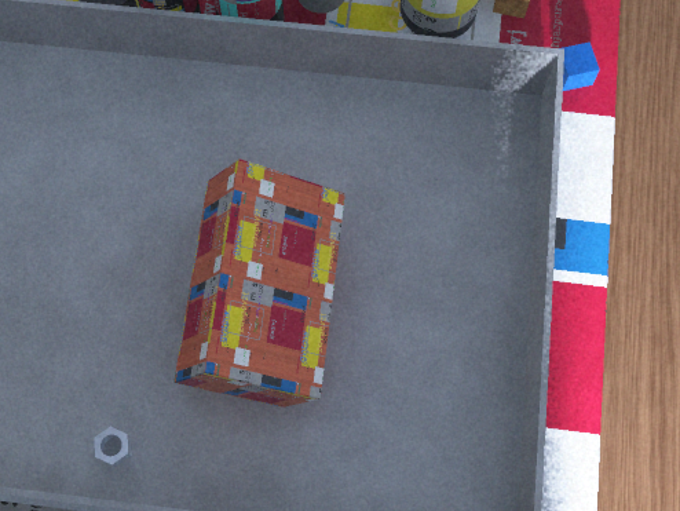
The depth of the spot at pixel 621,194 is 158.4 cm.
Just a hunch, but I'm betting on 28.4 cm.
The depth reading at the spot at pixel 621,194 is 158.4 cm.
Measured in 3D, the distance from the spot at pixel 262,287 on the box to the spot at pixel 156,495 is 18.4 cm.
